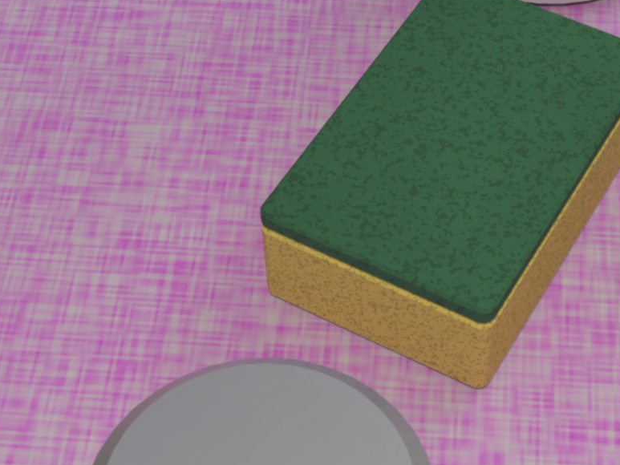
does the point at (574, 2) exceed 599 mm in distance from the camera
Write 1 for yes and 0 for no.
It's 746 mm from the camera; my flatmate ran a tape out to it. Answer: 1
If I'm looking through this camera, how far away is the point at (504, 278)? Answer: around 584 mm
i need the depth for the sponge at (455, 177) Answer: around 615 mm
